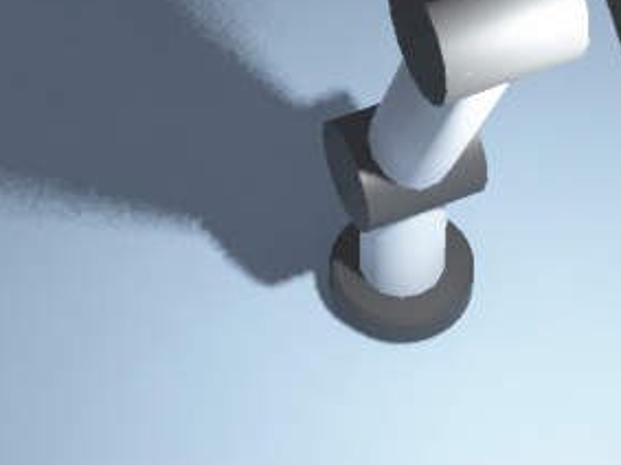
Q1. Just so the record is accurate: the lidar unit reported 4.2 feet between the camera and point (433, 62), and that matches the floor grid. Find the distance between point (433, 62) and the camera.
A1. 4.2 feet

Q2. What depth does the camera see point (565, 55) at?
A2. 4.3 feet

